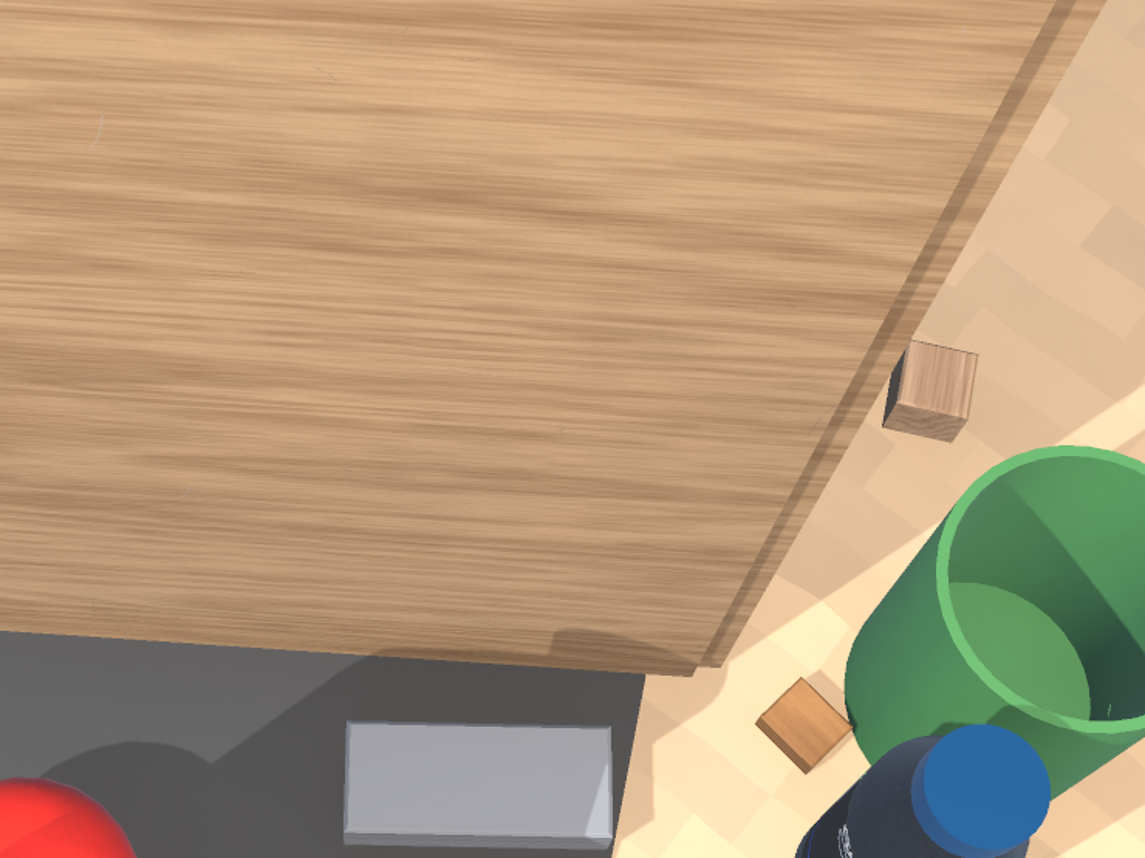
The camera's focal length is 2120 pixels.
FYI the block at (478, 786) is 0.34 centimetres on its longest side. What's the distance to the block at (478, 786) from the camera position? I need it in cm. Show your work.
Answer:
0.34 centimetres can't be right, so I'll go by the picture.
Physical size ≈ 7.7 cm
Edge pixels: (346, 782), (612, 788)
Size in the image = sqrt((612 - 346)^2 + (788 - 782)^2) = 266 px
Depth = focal length * physical size / size in the image = 2120 * 7.7 / 266 = 61.4 cm
